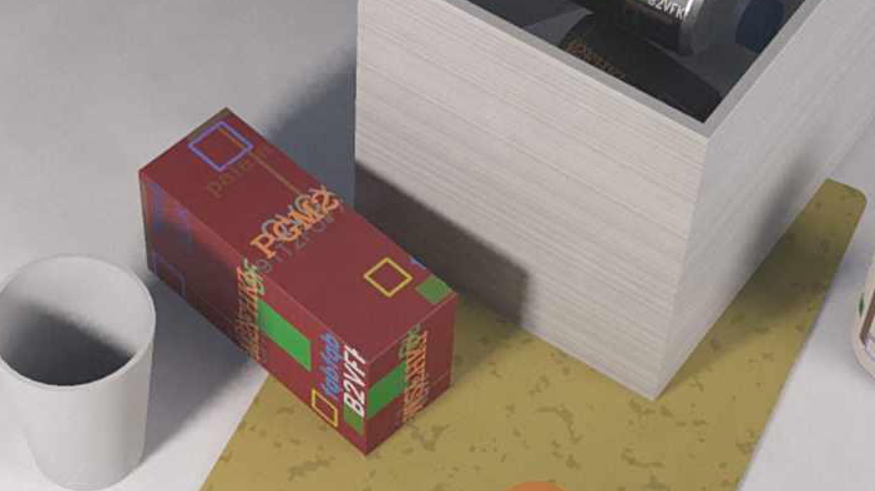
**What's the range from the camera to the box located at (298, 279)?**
1.25 m

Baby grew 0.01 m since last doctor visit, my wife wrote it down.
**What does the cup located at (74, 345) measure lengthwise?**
0.13 m

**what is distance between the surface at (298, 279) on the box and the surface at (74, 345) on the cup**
0.13 m

